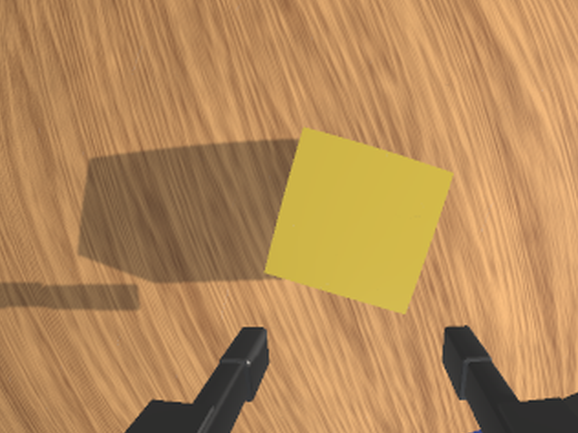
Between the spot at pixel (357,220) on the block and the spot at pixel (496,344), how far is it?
Roughly 13.8 centimetres
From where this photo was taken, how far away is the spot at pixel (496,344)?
Roughly 21.4 centimetres
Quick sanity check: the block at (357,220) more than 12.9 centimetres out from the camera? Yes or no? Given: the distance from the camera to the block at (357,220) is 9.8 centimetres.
No
